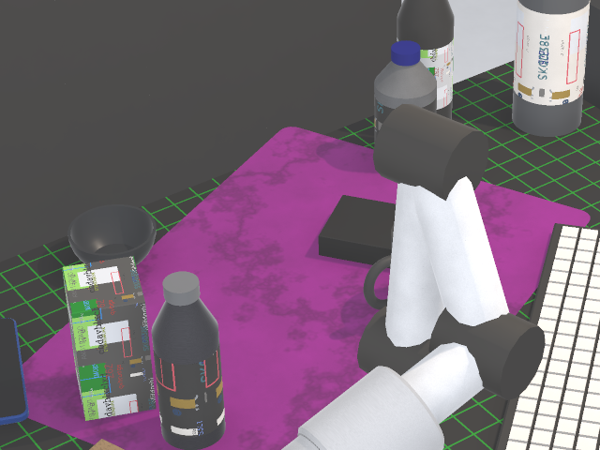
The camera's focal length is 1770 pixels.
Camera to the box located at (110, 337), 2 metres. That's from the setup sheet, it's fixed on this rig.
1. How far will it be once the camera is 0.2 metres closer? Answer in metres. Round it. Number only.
1.8
